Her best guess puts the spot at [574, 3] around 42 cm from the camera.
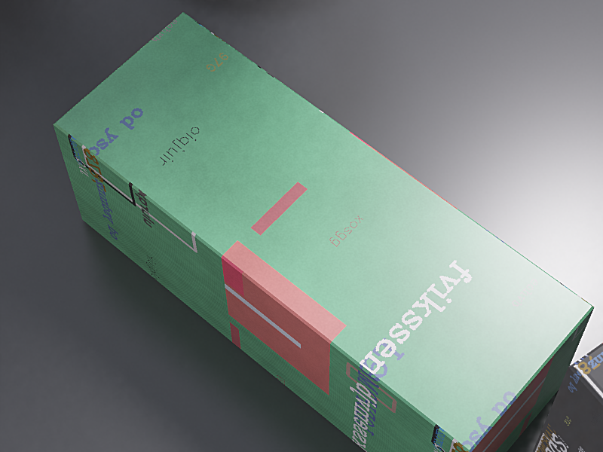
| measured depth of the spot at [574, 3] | 60.8 cm |
